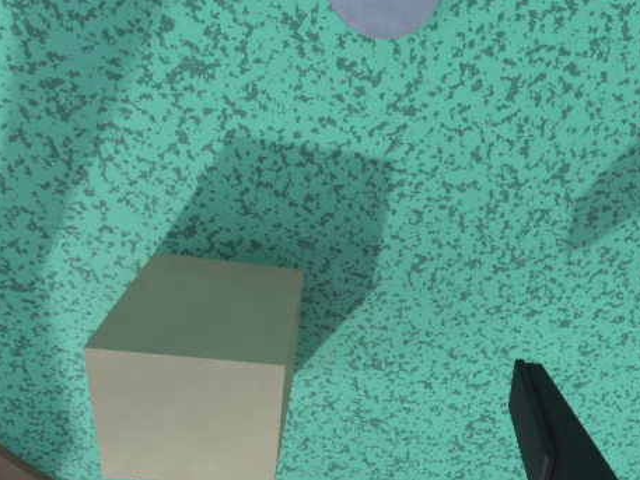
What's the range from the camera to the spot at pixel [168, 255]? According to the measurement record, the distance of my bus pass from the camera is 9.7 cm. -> about 10.5 cm
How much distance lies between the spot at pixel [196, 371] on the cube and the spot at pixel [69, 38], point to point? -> about 5.6 cm
